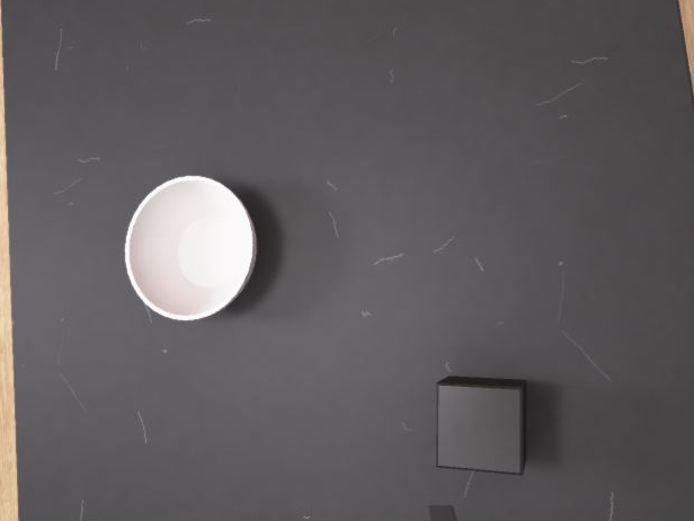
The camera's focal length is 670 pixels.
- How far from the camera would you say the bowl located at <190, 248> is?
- Looks like 51.3 cm.
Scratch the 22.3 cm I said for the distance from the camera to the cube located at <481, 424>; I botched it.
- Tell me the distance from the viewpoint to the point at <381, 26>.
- The point at <381, 26> sits about 48.5 cm away.
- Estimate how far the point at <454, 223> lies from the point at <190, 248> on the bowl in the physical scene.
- My estimate is 20 cm.
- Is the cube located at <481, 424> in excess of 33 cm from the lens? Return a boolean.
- True
